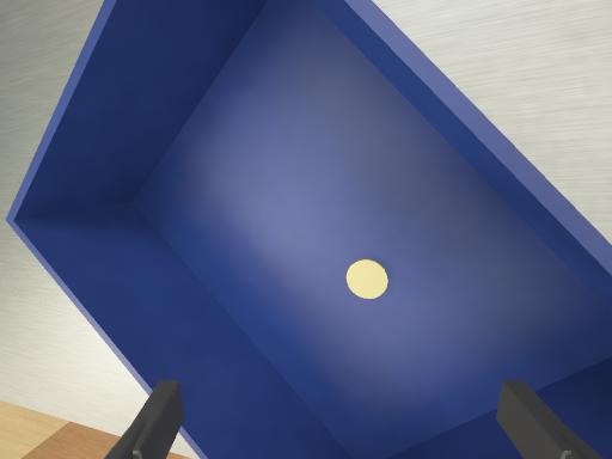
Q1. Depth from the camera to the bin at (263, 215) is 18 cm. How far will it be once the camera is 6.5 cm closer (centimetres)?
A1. 11.5 cm

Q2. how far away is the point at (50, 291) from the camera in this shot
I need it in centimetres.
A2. 26.8 cm

